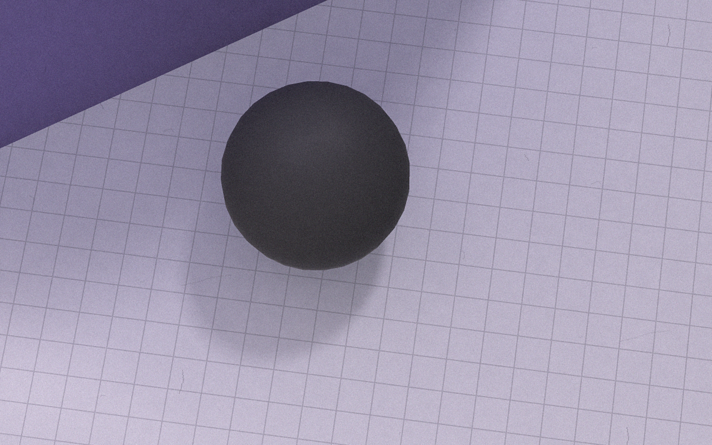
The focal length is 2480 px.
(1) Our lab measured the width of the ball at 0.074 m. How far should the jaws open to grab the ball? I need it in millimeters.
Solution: 74
